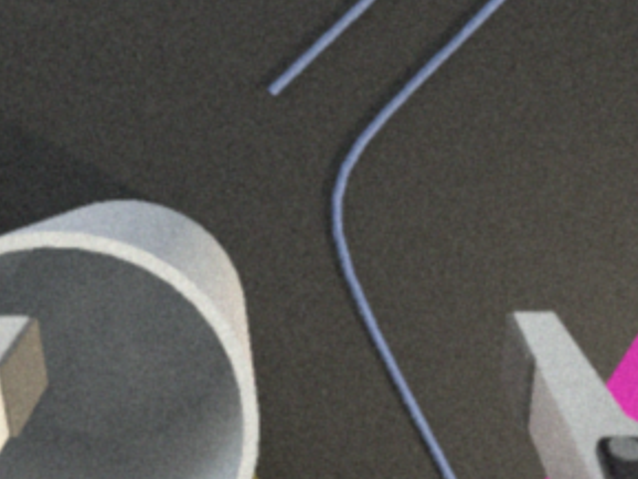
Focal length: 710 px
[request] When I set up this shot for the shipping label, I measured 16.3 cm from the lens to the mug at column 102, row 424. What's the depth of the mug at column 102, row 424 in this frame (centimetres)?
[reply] 16.3 cm
